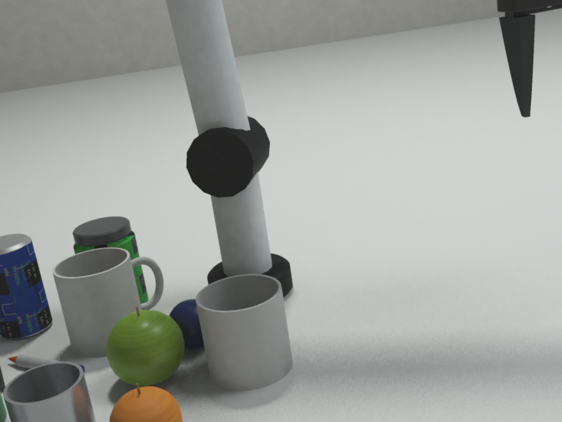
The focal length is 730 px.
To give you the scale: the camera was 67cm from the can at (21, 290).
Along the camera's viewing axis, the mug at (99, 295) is 61cm out.
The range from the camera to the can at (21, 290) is 67cm.
